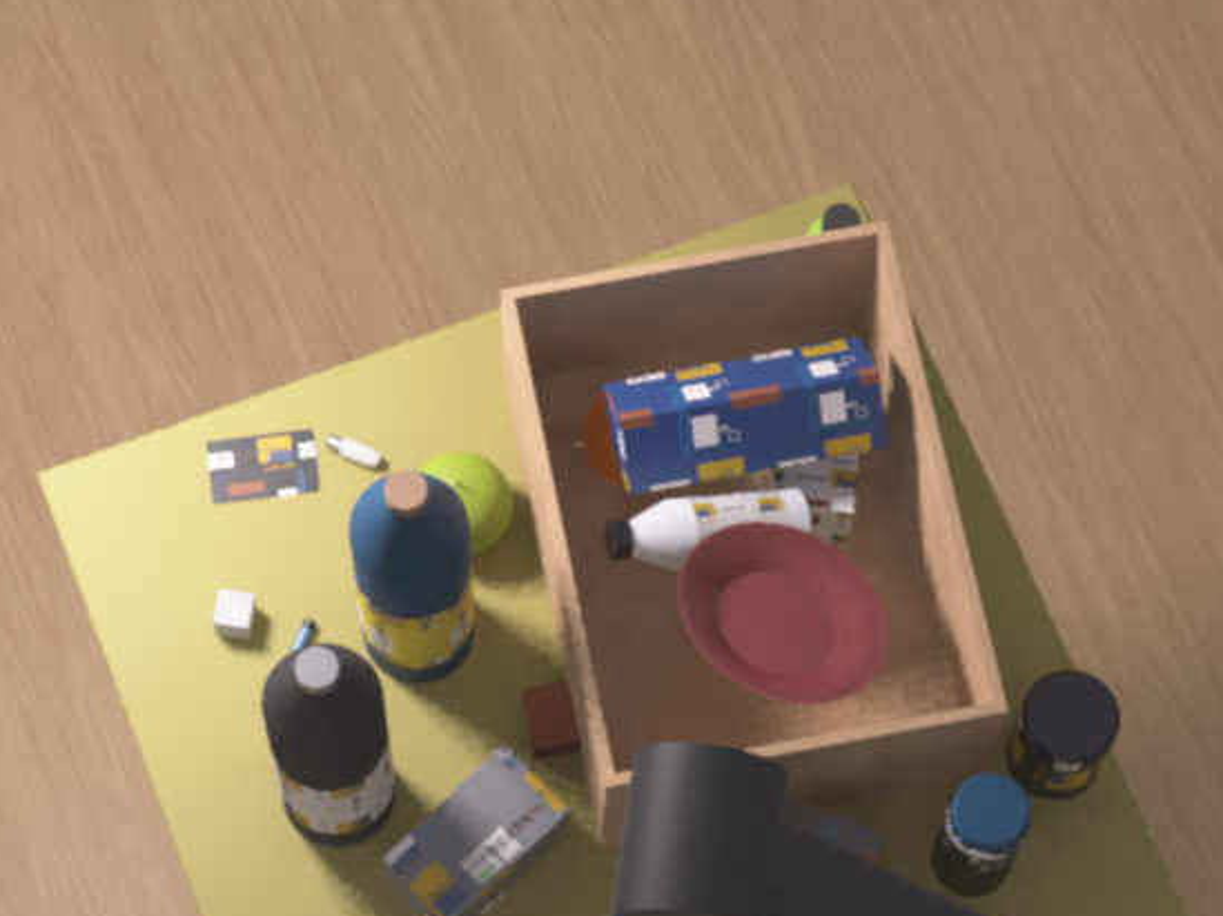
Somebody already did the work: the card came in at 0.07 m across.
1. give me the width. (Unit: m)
0.07
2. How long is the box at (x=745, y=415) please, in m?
0.27
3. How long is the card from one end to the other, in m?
0.11
